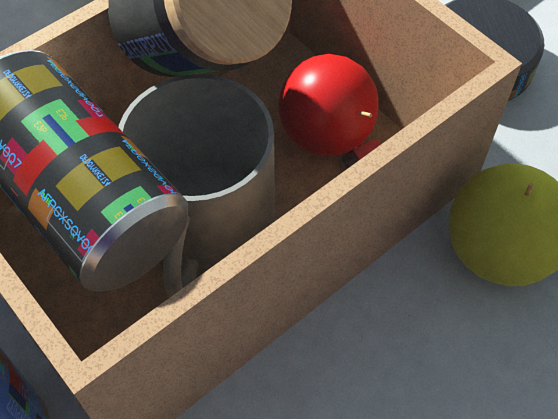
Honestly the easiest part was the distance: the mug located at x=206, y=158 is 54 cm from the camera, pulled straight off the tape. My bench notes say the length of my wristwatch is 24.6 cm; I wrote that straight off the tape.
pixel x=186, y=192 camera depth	53.7 cm.
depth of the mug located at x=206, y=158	54 cm.
